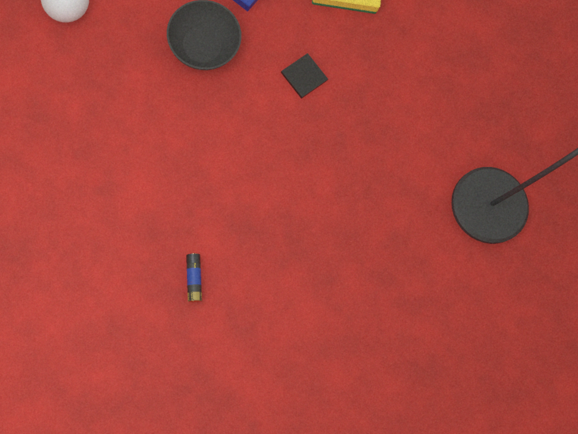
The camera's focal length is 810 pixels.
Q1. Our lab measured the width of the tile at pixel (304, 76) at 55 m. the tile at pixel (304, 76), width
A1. Roughly 55 millimeters. The 55 m figure must have the wrong number or unit.

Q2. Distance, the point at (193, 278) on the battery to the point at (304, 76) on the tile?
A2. approx. 376 millimeters

